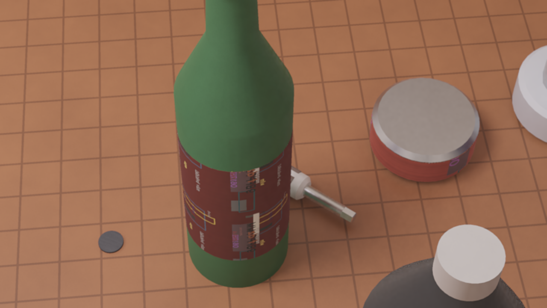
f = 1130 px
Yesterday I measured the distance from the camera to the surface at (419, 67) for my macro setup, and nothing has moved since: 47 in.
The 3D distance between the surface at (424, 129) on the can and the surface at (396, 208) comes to 3 in.
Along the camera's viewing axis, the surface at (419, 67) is 47 in out.
